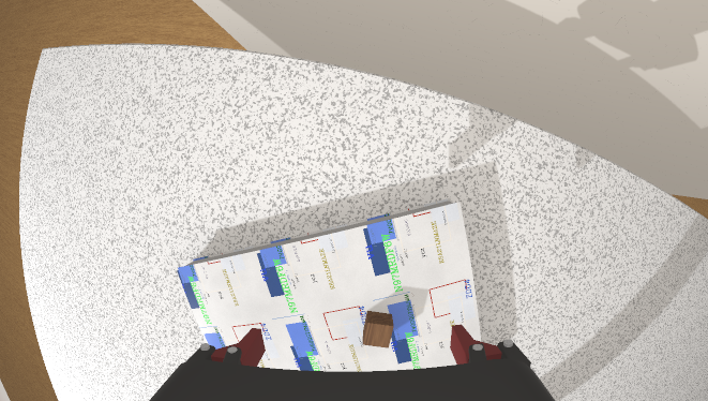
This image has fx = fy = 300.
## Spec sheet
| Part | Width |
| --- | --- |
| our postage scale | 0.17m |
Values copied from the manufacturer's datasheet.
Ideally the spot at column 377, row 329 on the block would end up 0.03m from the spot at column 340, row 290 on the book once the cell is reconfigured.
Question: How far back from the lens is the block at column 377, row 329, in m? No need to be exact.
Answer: ~0.19m.

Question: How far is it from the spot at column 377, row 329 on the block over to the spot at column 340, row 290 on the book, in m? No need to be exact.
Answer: ~0.04m.

